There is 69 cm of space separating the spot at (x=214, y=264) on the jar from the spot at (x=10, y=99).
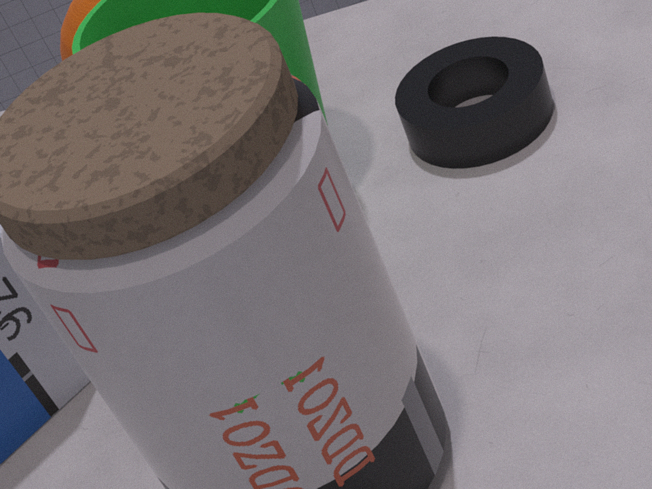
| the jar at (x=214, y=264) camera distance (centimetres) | 28 |
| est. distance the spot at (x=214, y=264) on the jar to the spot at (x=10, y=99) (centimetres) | 69 |
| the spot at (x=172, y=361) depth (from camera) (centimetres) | 29 |
